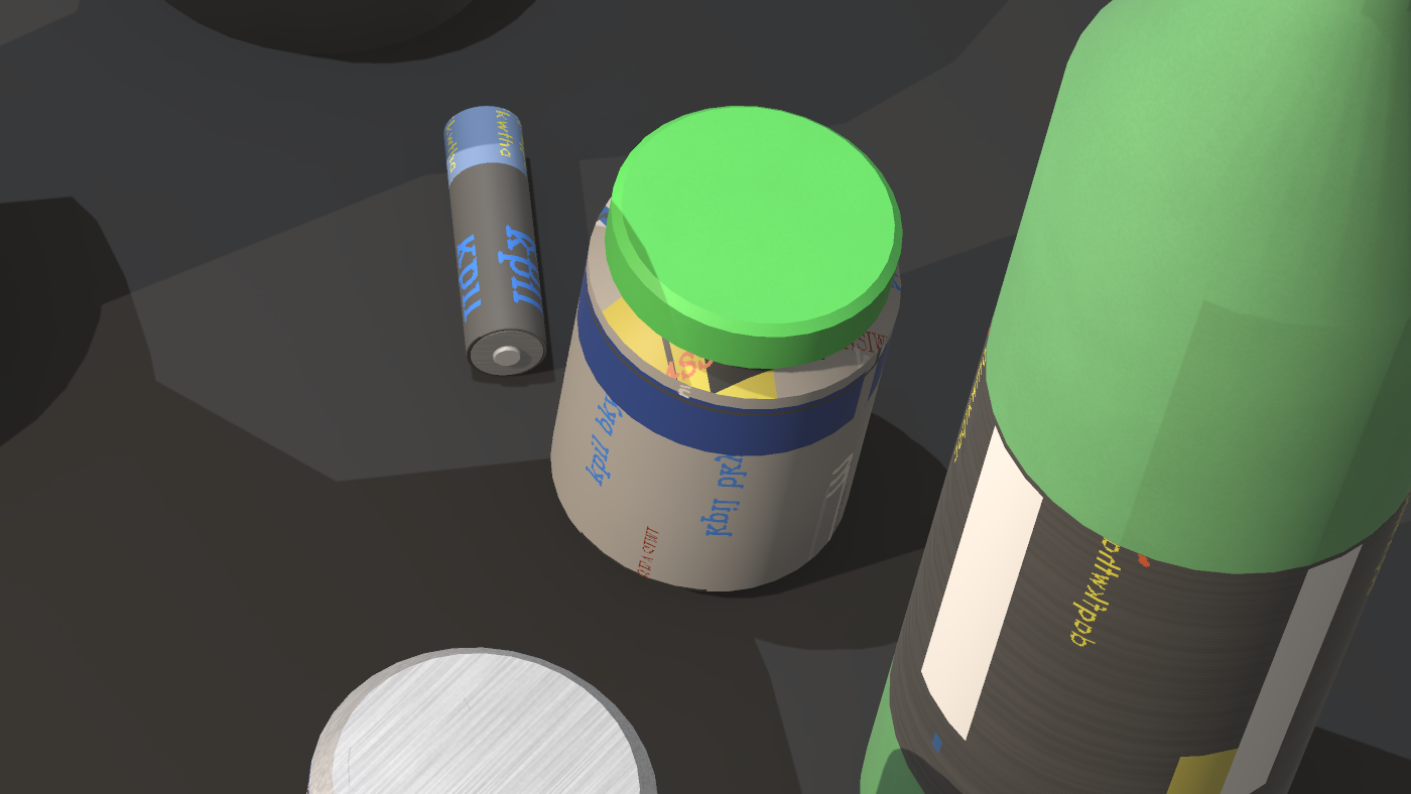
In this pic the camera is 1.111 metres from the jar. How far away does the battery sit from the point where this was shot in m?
1.211
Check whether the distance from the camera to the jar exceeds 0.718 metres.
Yes.
